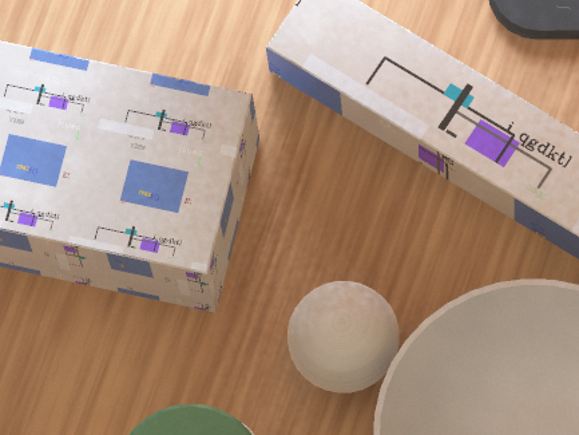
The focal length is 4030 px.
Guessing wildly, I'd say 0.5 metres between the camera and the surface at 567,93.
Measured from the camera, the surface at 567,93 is 2 metres away.
